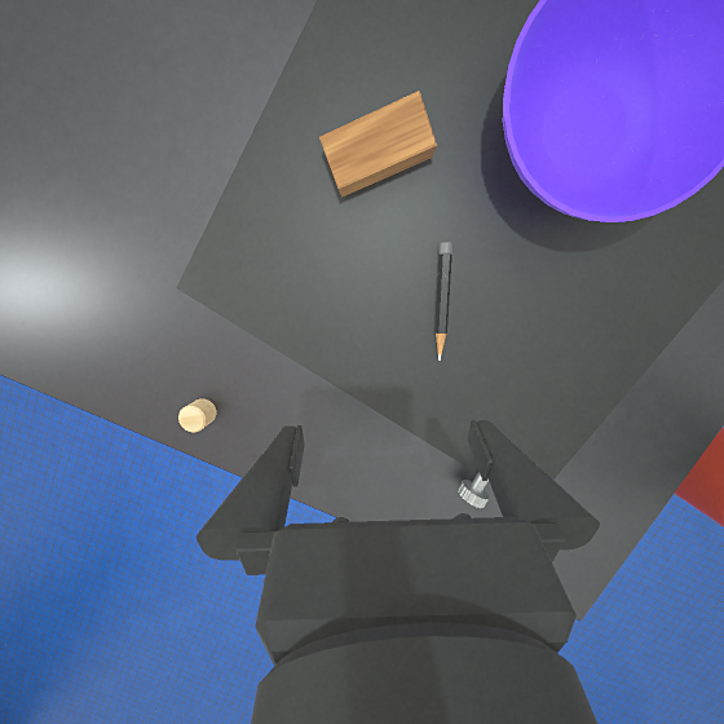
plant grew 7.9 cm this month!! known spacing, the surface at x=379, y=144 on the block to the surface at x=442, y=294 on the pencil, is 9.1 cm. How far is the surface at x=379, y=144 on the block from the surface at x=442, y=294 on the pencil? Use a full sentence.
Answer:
The vector from the surface at x=379, y=144 on the block to the surface at x=442, y=294 on the pencil has a length of 9.1 cm.
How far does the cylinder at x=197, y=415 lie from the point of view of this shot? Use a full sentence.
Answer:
Seen from the camera, the cylinder at x=197, y=415 lies at a depth of 22.5 cm.
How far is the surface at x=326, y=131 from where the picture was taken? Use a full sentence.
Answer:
The surface at x=326, y=131 has a depth from the camera of 20.2 cm.
